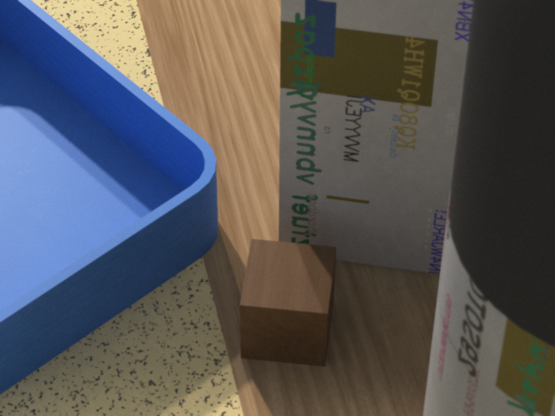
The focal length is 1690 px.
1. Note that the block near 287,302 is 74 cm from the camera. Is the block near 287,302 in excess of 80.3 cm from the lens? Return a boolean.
false
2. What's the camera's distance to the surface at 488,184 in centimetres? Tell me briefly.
The surface at 488,184 has a depth from the camera of 49.3 cm.
